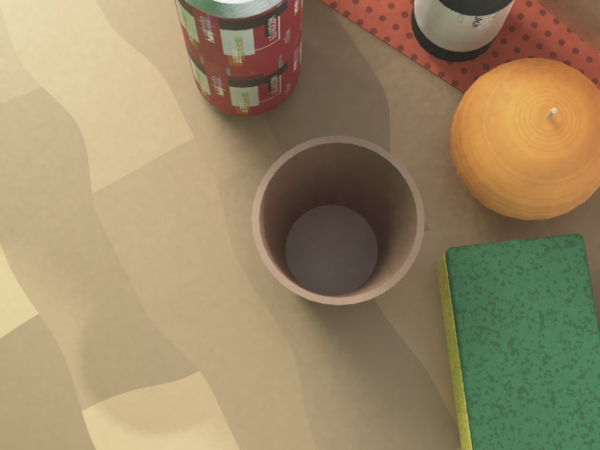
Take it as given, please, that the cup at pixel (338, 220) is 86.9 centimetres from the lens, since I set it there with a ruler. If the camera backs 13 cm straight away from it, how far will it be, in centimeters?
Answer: 99.9 cm
